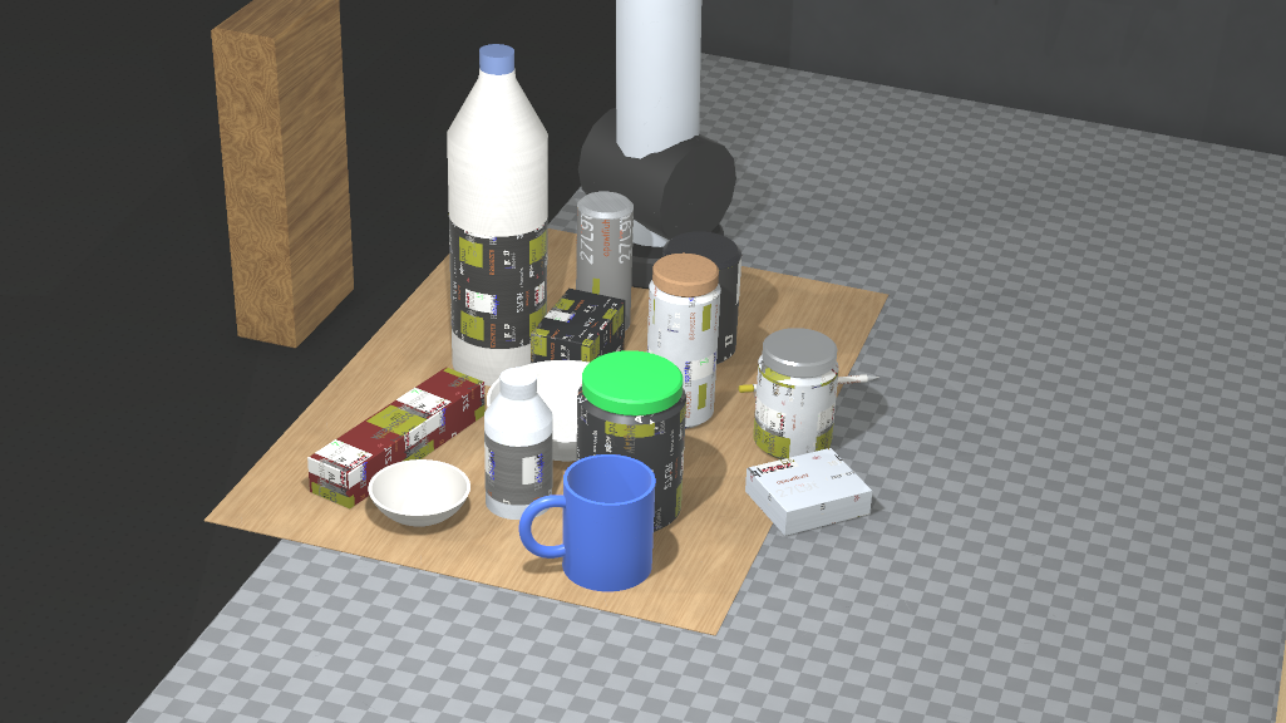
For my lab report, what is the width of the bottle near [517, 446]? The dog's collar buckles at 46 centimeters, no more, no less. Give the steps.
Depth: about 174.7 cm
Edges: (484, 443), (552, 443)
Size in pixels = 552 - 484 = 68 px
Focal length: about 2110 px
Physical size = depth * size in pixels / focal length = 174.7 * 68 / 2110 = 5.6 cm
